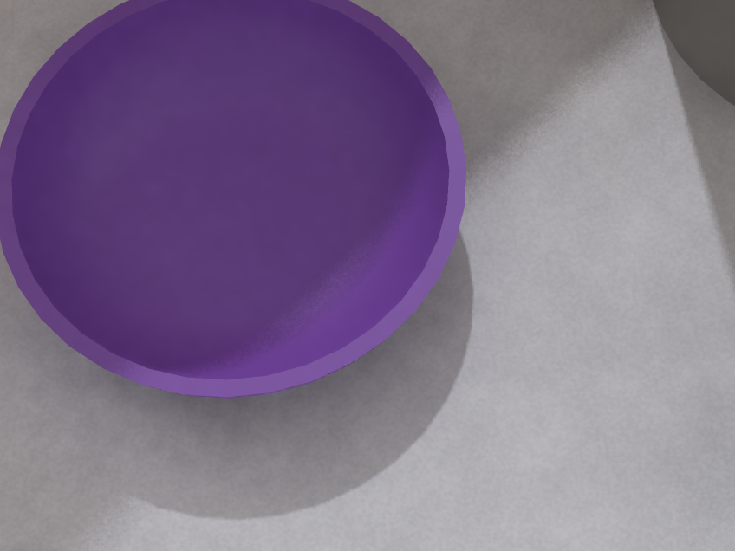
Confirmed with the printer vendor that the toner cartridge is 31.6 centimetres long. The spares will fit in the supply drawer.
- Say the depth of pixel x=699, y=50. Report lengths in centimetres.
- 32.3 centimetres.
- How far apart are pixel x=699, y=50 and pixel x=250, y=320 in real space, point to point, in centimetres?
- 9.9 centimetres.
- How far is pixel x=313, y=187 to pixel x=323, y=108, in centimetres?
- 1.6 centimetres.
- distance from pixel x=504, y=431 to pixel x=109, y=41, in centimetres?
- 10 centimetres.
